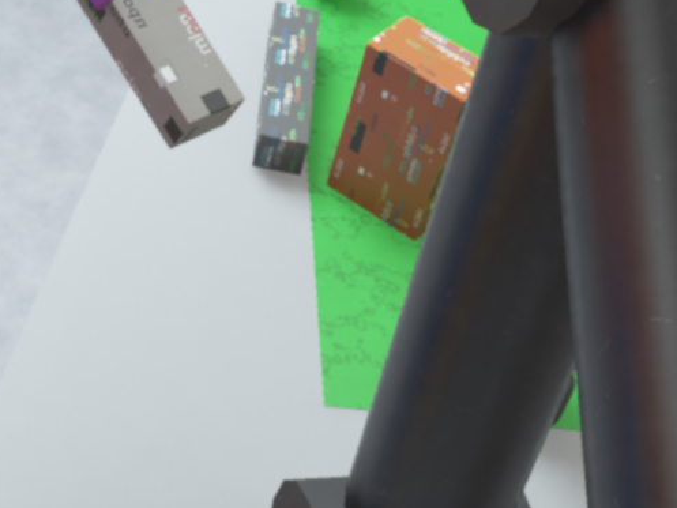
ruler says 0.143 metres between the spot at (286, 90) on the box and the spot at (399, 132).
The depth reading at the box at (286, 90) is 1.258 metres.
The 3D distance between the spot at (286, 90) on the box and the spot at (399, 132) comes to 0.143 metres.
